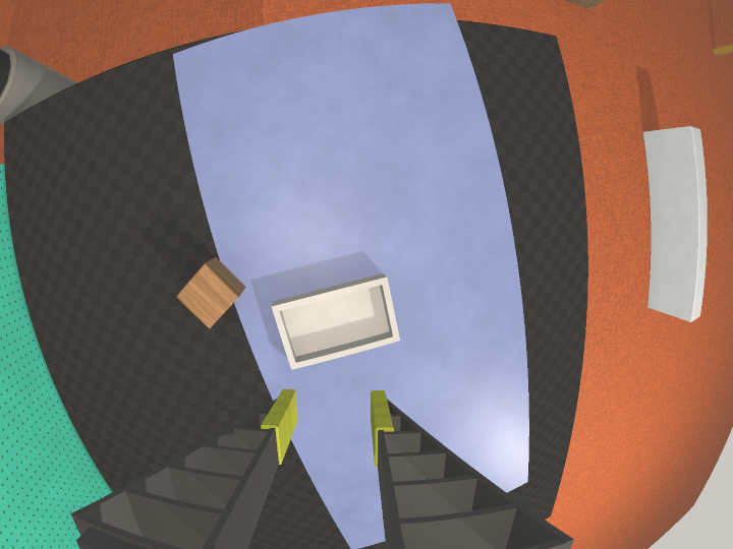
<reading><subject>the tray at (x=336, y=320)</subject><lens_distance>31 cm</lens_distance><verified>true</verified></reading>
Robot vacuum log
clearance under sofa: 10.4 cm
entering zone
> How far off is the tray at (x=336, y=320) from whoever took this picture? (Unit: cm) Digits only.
31
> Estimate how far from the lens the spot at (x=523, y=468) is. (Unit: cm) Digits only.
40.7
